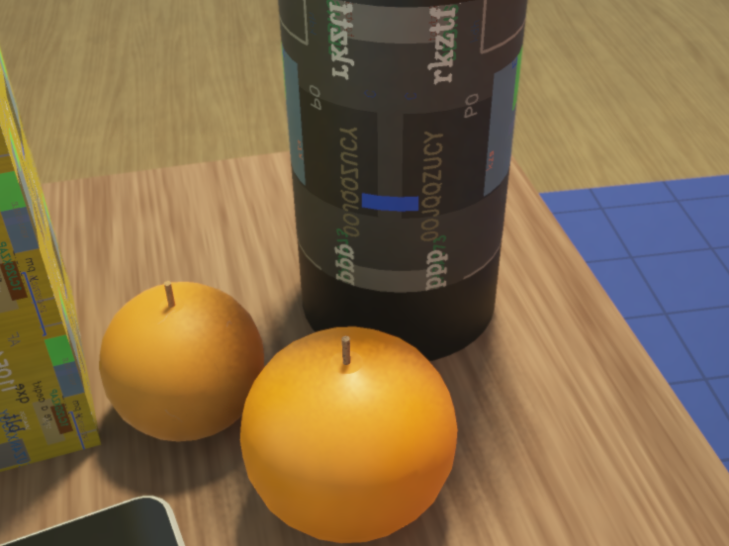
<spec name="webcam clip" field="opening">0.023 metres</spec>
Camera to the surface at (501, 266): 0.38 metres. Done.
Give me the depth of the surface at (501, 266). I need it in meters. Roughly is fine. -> 0.38 metres
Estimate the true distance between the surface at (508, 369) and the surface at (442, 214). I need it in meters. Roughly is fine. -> 0.07 metres
